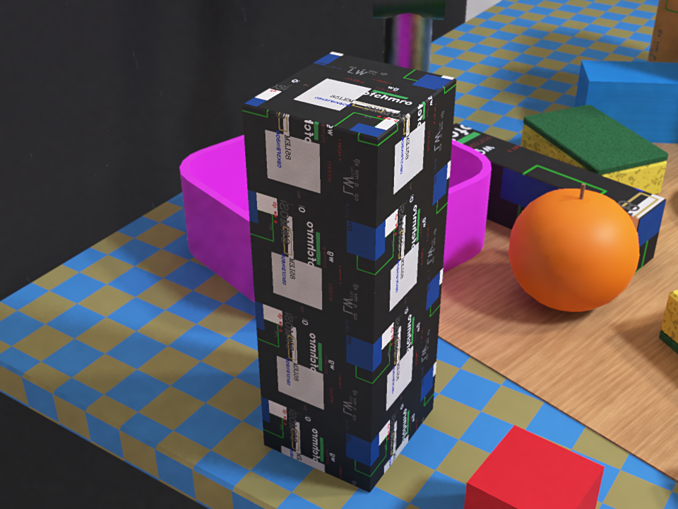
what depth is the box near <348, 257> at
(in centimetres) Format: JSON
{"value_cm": 39}
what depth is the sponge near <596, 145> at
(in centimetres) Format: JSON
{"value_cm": 72}
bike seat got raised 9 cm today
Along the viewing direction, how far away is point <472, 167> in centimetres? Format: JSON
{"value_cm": 65}
